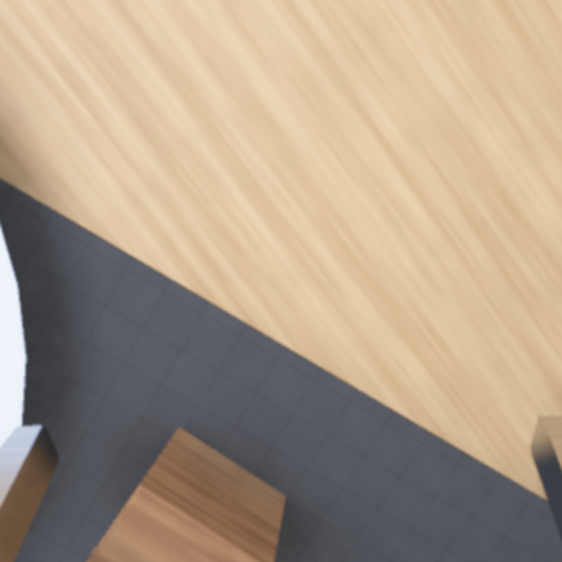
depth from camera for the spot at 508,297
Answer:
About 14.6 cm from the camera.
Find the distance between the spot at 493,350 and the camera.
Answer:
Roughly 14.8 cm from the viewpoint.
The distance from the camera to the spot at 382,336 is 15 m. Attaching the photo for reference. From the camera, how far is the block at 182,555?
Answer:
I'd say 12.6 cm.
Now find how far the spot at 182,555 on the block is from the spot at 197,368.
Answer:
~4.6 cm
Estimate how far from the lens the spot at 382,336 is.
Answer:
15 m can't be right. It looks like about 15 cm.
